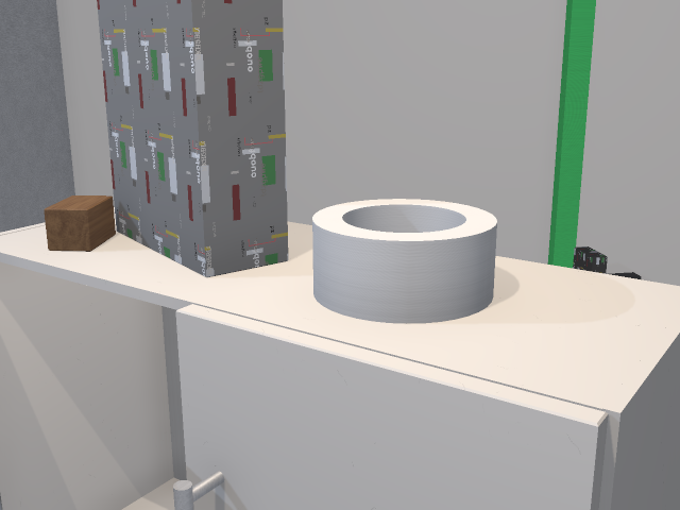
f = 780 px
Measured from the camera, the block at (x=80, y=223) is 0.578 m away.
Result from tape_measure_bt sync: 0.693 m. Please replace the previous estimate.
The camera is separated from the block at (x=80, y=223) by 0.693 m.
